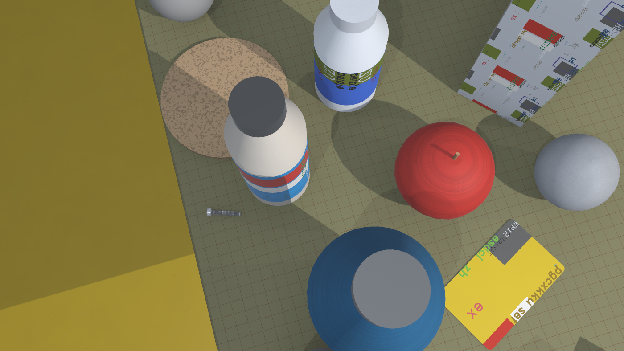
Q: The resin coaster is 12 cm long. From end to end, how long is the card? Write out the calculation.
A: Distance ~ 41.5 cm
Edge pixels: (462, 324), (538, 243)
Span in pixels = sqrt((538 - 462)**2 + (324 - 243)**2) = 111 px
Focal length ~ 550 px
Real span = distance * span in pixels / focal length = 41.5 * 111 / 550 = 8.4 cm
